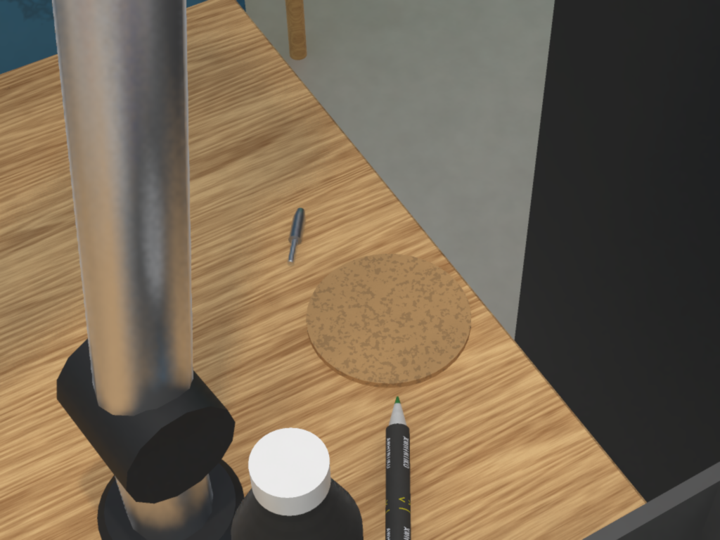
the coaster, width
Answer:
roughly 9.2 cm
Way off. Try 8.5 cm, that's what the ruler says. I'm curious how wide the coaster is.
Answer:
8.5 cm
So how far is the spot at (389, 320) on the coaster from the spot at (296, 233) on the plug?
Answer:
roughly 7.7 cm
